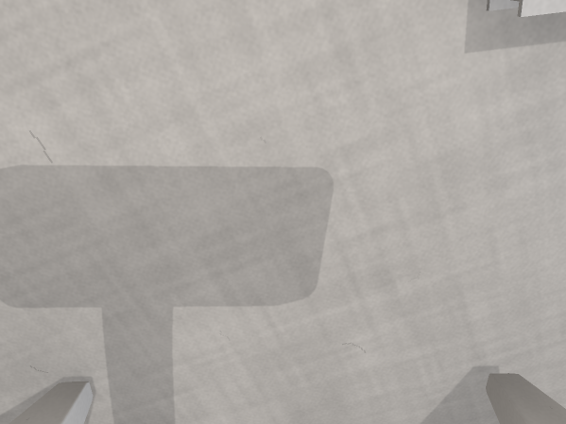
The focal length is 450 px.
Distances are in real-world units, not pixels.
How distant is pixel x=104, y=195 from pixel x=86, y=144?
1 centimeter.

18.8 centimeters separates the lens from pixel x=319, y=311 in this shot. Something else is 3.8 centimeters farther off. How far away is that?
22.6 centimeters.

